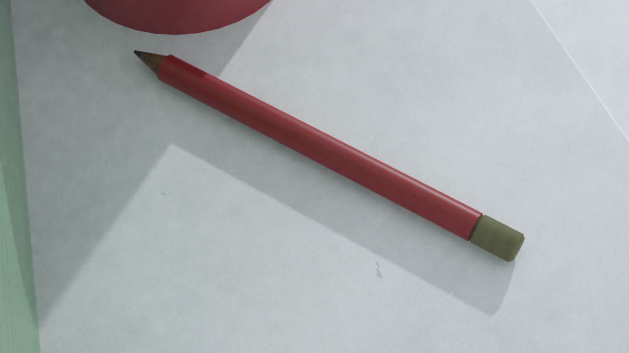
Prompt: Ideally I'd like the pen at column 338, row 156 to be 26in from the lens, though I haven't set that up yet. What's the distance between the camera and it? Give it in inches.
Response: Maybe 12.3in.

